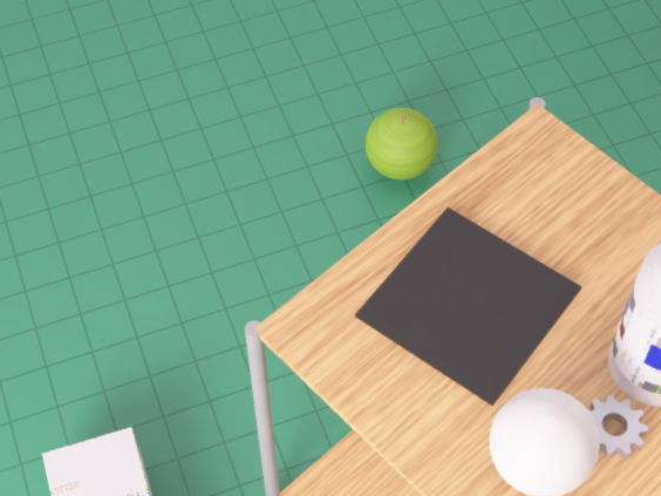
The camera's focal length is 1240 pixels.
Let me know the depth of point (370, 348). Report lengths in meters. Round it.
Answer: Close to 0.72 m.
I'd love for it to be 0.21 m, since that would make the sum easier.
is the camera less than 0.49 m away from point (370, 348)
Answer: no
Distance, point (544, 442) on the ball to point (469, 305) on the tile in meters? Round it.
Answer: It's about 0.12 m.
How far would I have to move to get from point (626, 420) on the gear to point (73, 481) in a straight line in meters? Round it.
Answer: It comes to 0.41 m.
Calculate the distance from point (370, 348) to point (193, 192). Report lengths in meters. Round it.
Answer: Somewhere around 0.43 m.
